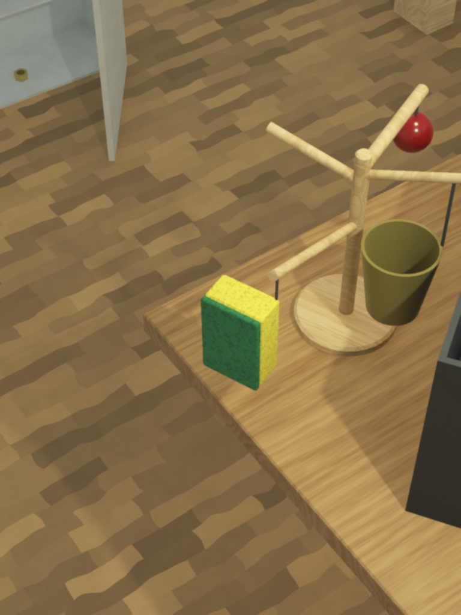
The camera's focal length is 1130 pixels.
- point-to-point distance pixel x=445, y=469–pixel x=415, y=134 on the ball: 35 centimetres.
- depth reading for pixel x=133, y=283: 241 centimetres.
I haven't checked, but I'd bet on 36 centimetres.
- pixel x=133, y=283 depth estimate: 241 centimetres.
